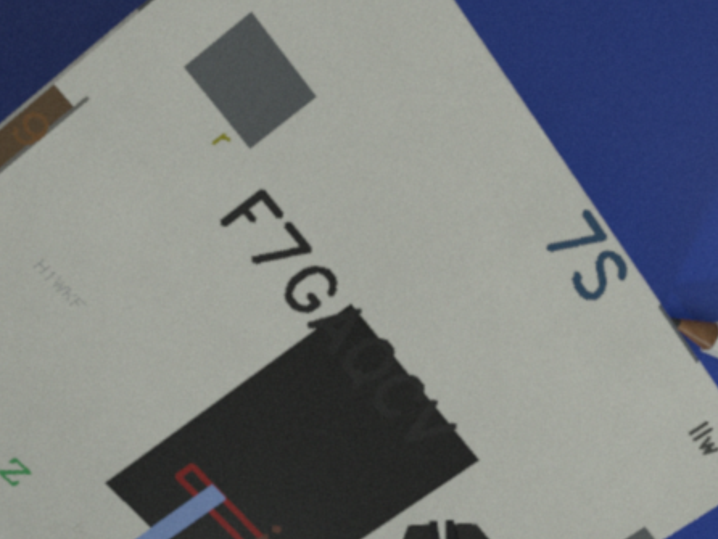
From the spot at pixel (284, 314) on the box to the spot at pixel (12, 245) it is 5 centimeters.
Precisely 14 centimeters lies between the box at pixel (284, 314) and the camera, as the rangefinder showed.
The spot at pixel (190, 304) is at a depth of 14 centimeters.
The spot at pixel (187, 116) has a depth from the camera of 13 centimeters.
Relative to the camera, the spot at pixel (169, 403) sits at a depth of 15 centimeters.
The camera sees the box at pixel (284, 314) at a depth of 14 centimeters.
